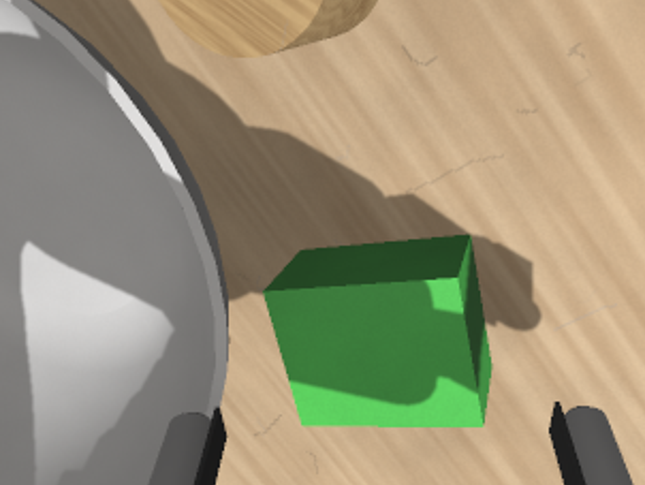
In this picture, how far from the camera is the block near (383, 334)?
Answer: Around 0.14 meters
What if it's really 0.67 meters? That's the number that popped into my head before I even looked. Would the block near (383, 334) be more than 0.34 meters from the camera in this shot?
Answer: No
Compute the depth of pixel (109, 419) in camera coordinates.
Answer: Around 0.19 meters
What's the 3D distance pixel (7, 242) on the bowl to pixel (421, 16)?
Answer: Around 0.15 meters
